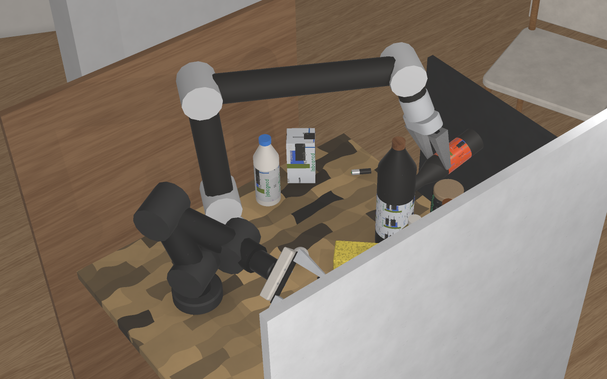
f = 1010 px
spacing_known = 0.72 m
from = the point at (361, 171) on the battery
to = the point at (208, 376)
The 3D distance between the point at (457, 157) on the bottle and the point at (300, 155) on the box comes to 0.39 m.
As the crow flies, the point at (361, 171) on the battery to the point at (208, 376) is 0.72 m.
